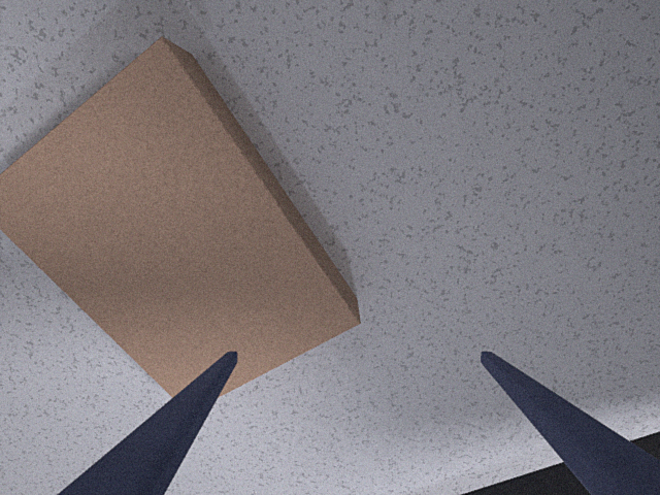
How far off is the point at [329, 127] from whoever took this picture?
0.217m
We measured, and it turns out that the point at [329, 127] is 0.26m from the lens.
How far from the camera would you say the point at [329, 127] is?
0.26m
